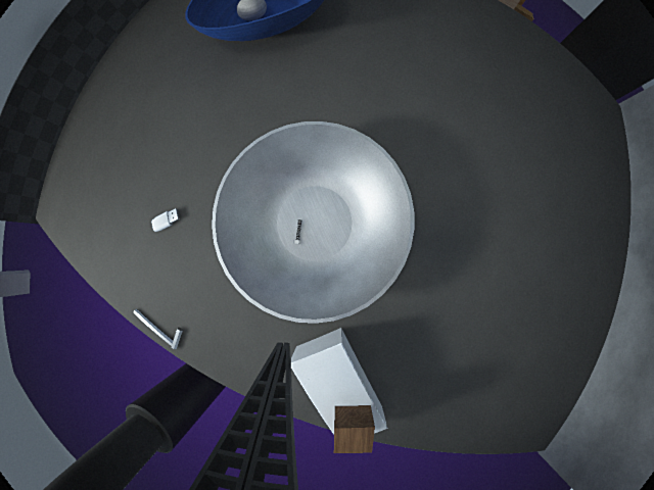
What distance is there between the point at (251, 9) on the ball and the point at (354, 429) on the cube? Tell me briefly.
They're about 45.2cm apart.
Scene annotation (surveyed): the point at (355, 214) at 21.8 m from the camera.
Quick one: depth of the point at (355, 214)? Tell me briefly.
It looks closer to 21.8cm, so I'd double-check that 21.8 m.
